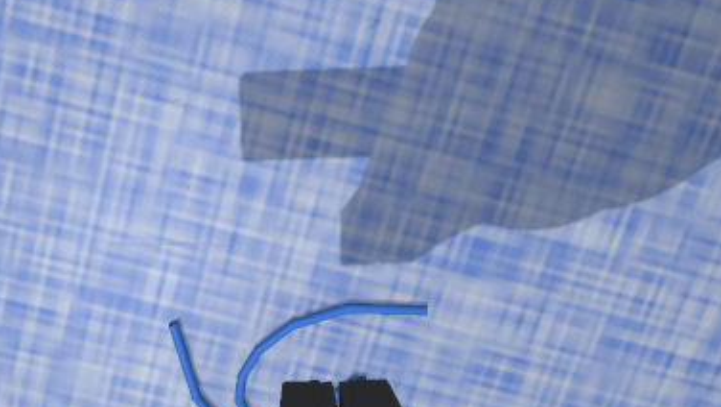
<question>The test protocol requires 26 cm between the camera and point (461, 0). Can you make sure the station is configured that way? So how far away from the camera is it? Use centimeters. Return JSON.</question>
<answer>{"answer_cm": 14.4}</answer>
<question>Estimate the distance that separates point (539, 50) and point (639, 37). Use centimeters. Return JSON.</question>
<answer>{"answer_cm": 2.8}</answer>
